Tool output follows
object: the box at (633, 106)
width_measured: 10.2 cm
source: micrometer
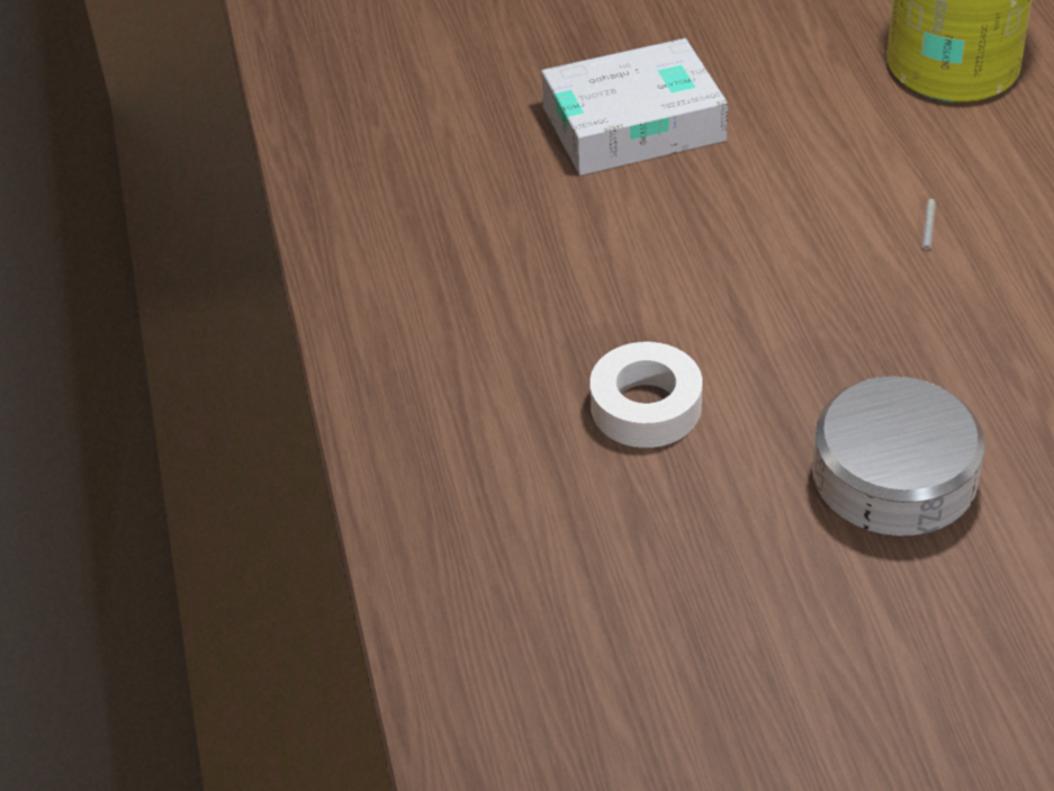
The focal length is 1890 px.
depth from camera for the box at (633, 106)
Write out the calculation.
Real span ≈ 10.2 cm (as stated)
Edge pixels: (553, 124), (715, 86)
Span in pixels = √((715 − 553)² + (124 − 86)²) = 166 px
Depth = focal length × real span / span in pixels = 1890 × 10.2 / 166 = 116.1 cm
